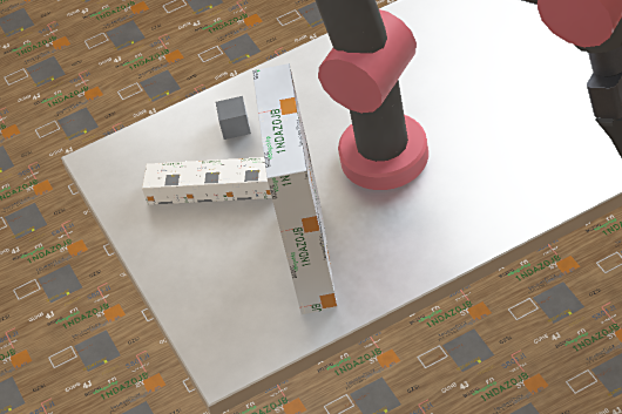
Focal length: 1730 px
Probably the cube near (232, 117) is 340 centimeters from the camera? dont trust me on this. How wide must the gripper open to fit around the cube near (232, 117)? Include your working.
Distance from the camera ≈ 253.3 cm
Endpoints: (218, 121), (247, 114)
Apparent size = √((247 - 218)² + (121 - 114)²) = 30 px
True size = distance from the camera · apparent size / focal length = 253.3 · 30 / 1730 = 4.4 cm
